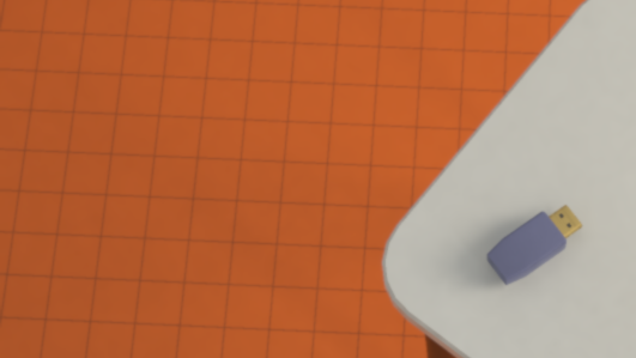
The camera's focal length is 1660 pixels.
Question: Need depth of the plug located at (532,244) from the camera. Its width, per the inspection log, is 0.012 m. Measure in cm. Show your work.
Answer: Actual span ≈ 1.2 cm (as stated)
Edges: (522, 224), (546, 260)
Span in pixels = √((546 - 522)² + (260 - 224)²) = 43 px
Distance from the camera = focal length · actual span / span in pixels = 1660 · 1.2 / 43 = 46.3 cm
